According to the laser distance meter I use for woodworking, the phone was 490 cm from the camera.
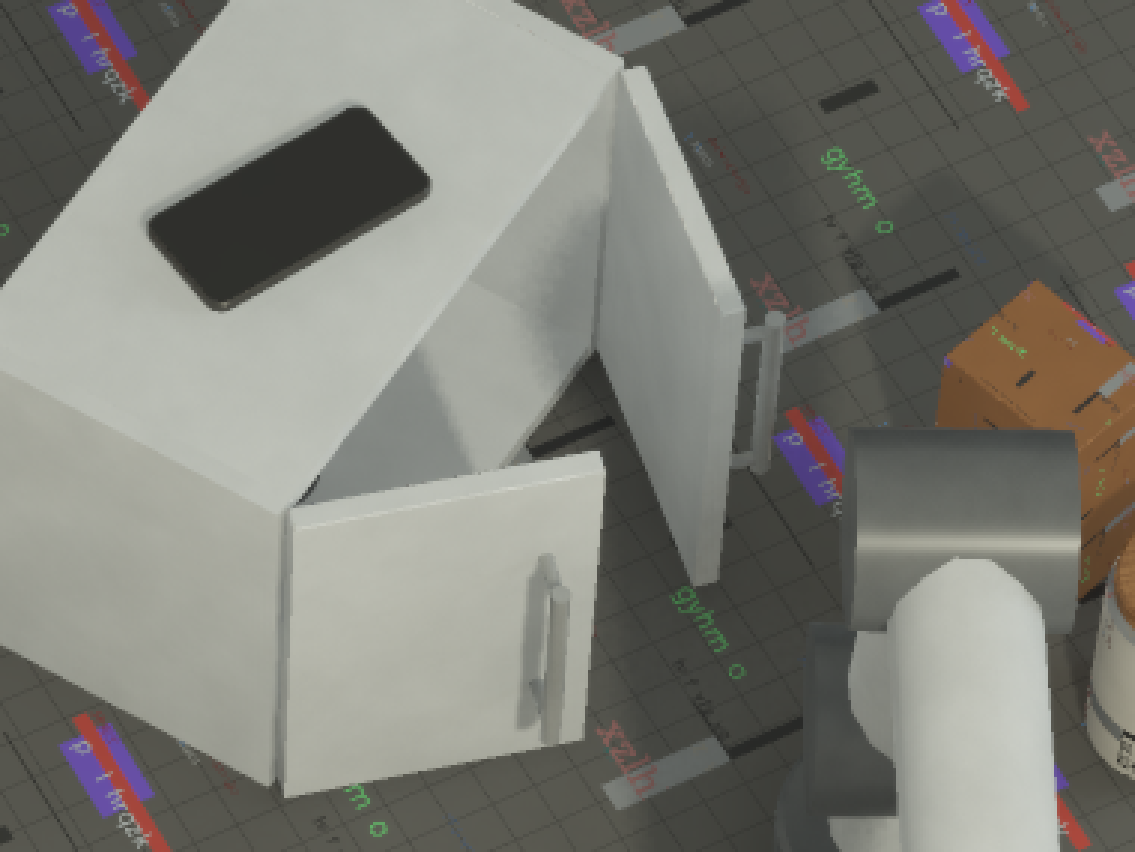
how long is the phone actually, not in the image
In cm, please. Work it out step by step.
Distance from the camera ≈ 490.0 cm (from the question)
Edges: (178, 270), (401, 144)
Size in pixels = √((401 − 178)² + (270 − 144)²) = 256 px
Focal length ≈ 9420 px
Actual size = distance from the camera × size in pixels / focal length = 490.0 × 256 / 9420 = 13.3 cm
